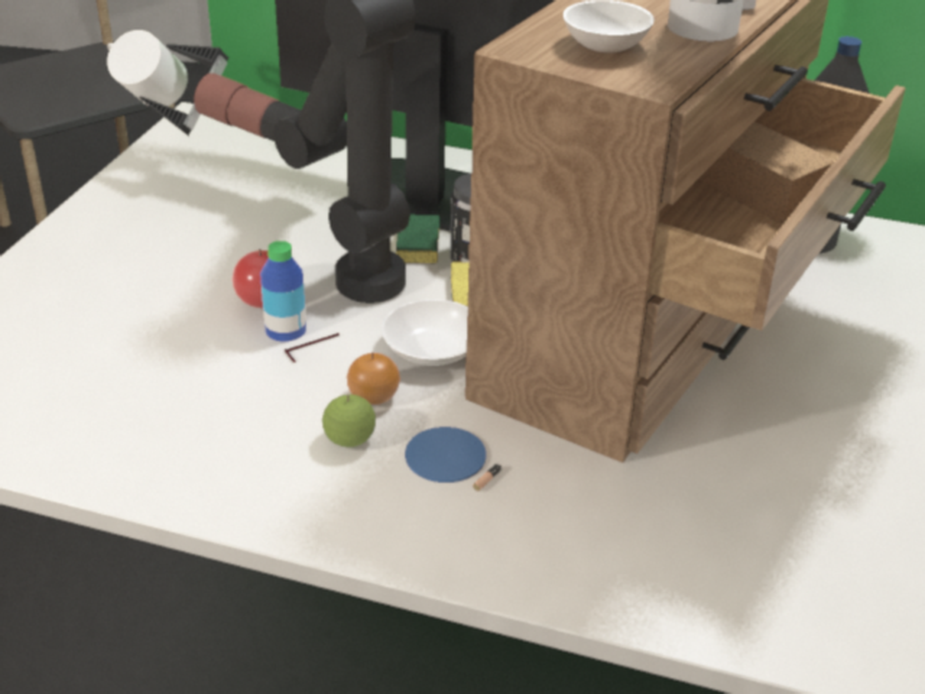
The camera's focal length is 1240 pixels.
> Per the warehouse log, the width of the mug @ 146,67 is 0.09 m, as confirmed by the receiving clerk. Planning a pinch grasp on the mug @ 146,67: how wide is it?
0.09 m.
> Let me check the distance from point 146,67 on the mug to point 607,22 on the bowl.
Around 0.9 m.
